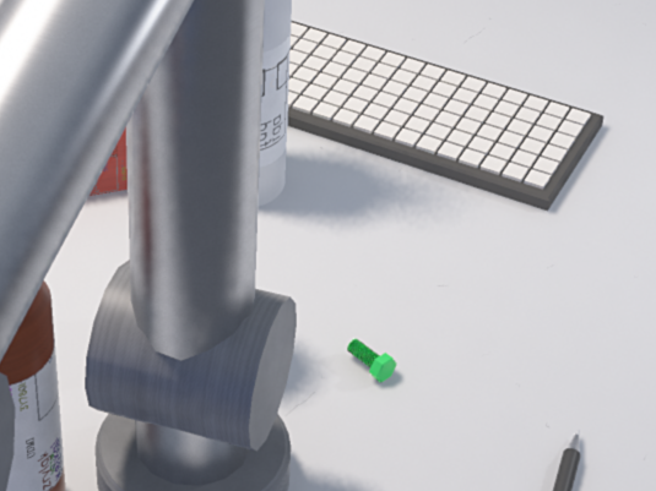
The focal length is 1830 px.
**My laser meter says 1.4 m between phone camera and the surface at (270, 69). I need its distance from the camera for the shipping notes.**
It's 1.4 m, as stated.

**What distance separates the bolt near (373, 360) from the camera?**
That's 1.336 m.

